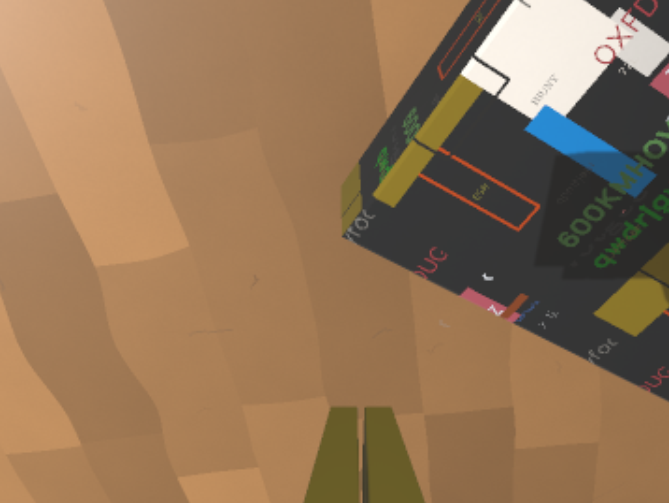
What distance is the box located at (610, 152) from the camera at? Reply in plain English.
5.2 inches from the camera.
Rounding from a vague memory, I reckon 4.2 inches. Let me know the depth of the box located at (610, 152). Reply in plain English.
Roughly 5.2 inches.
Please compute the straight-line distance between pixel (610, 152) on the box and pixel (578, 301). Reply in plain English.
Somewhere around 1.4 inches.
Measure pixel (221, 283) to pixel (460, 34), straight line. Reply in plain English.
3.2 inches
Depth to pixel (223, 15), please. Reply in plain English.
Somewhere near 5.5 inches.
